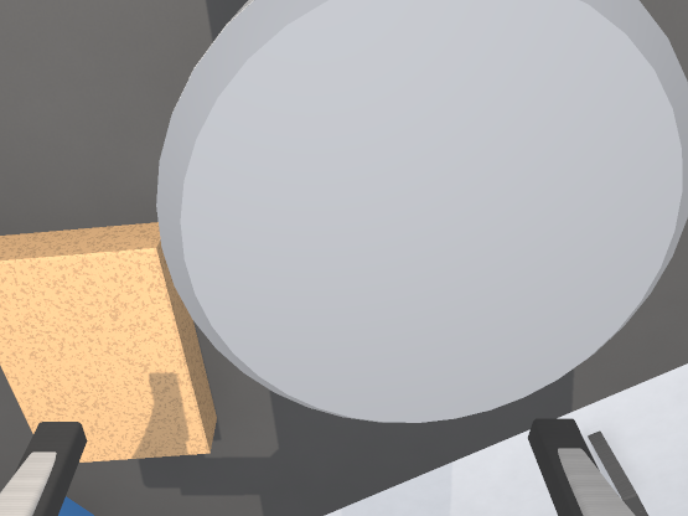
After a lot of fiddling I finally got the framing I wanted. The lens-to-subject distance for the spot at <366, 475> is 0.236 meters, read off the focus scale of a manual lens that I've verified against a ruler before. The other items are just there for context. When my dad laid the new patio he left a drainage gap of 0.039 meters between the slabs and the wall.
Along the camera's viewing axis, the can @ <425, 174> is 0.066 meters out.
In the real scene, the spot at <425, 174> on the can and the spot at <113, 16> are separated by 0.118 meters, point to point.
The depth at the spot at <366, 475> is 0.236 meters.
